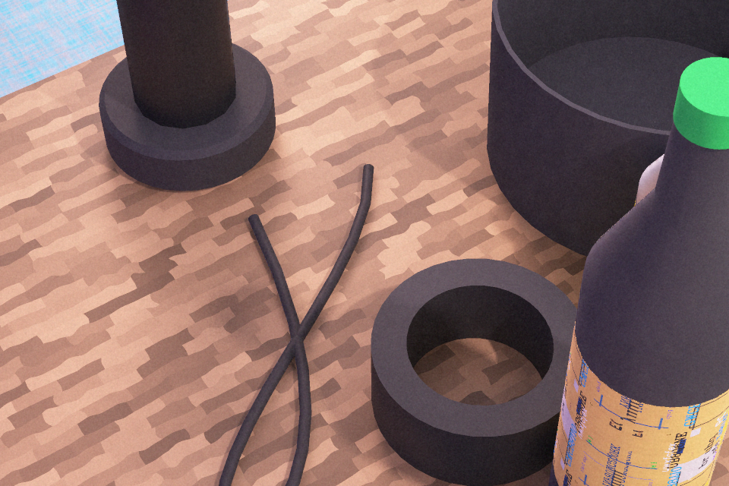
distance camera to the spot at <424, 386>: 76.6 centimeters
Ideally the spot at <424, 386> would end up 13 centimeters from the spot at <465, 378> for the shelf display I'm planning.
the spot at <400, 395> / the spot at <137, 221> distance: 22.4 centimeters
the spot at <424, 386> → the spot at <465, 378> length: 6.5 centimeters
